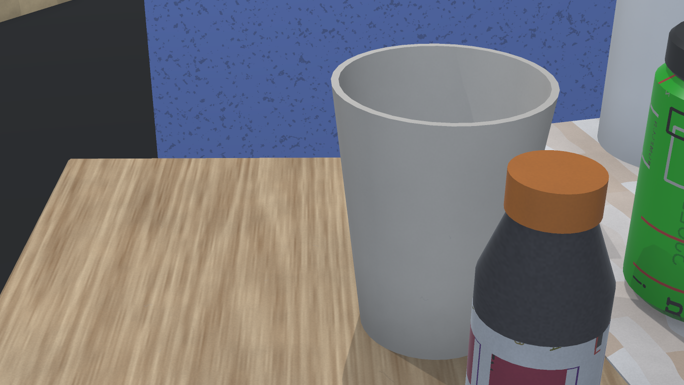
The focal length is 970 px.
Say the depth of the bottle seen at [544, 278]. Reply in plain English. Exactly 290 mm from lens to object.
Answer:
In camera coordinates, the bottle seen at [544, 278] has a depth of 290 mm.
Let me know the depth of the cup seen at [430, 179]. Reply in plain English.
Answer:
The distance between the lens and the cup seen at [430, 179] is 357 mm.
